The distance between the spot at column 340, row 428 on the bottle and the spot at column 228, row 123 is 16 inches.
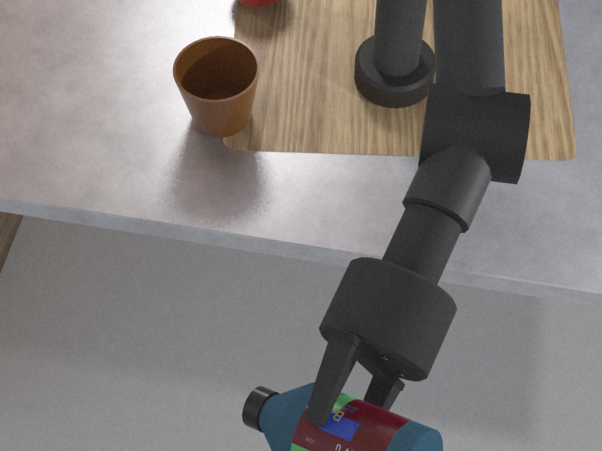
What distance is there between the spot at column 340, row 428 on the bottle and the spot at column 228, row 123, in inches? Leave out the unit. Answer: 16
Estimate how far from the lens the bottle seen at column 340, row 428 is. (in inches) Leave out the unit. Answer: 21
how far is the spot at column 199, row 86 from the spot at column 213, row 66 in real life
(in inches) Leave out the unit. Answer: 1
